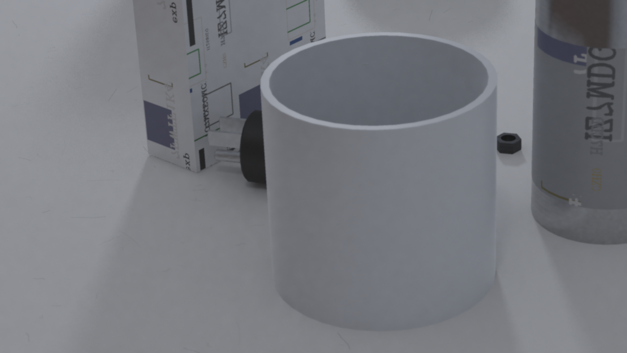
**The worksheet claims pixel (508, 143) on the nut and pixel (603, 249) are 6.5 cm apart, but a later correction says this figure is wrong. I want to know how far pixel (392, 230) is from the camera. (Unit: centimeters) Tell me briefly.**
Around 54.1 cm.

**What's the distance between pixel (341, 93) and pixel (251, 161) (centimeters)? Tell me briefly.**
Approximately 6.1 cm.

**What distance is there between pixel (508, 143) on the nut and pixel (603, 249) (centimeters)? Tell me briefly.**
Around 8.5 cm, point to point.

